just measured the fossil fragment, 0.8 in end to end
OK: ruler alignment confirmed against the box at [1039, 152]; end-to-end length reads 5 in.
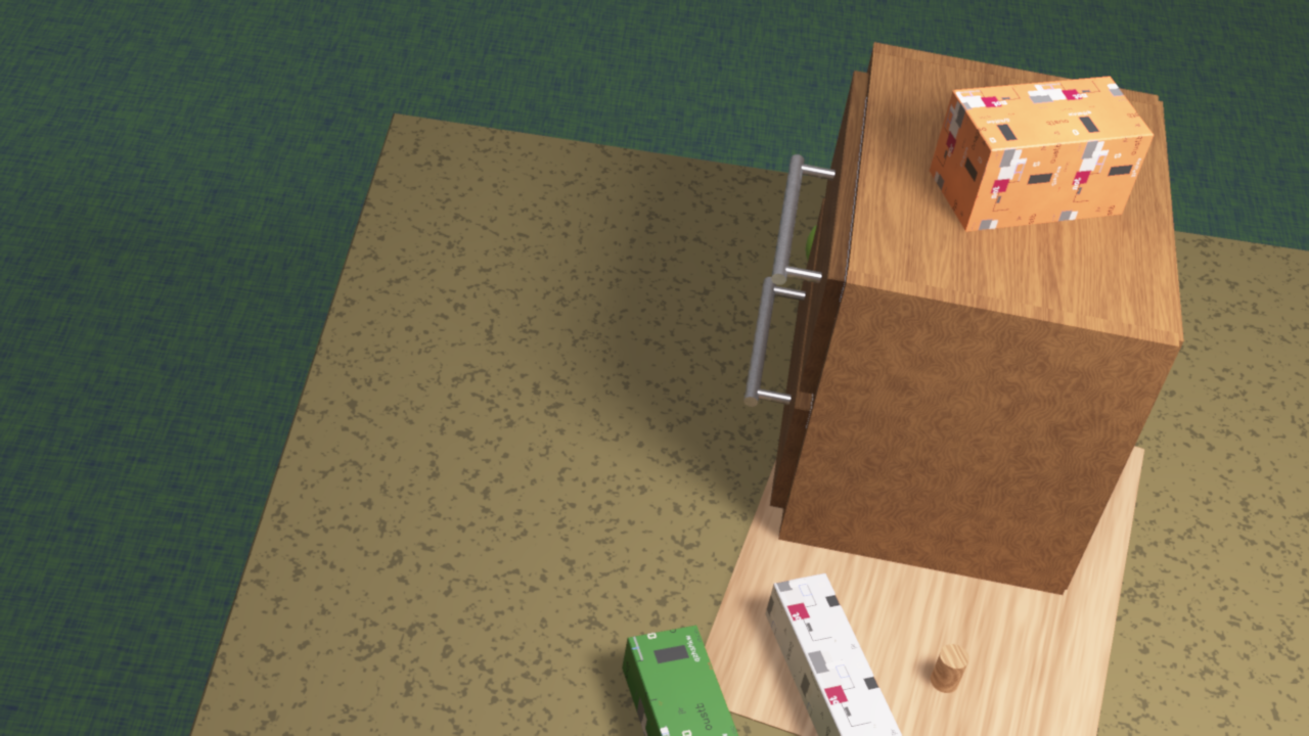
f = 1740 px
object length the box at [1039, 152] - 5 in
